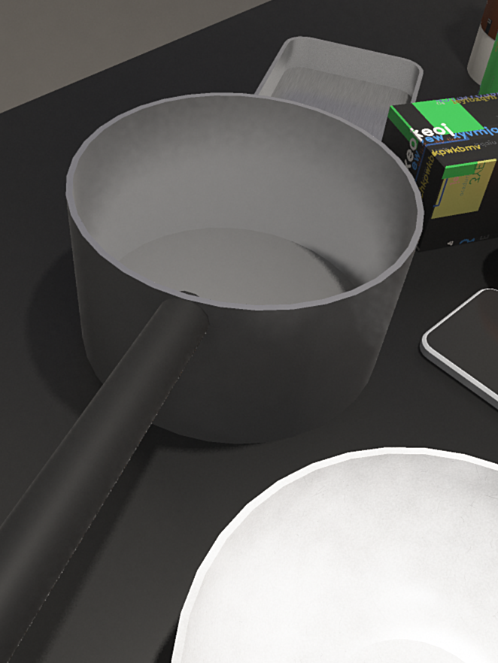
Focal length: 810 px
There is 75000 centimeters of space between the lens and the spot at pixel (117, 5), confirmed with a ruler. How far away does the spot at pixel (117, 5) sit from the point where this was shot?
I think there's been a mix-up: it looks like 258.1 centimeters, not 75000 centimeters.
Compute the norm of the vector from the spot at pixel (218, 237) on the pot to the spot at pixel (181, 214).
It's about 2.7 centimeters.
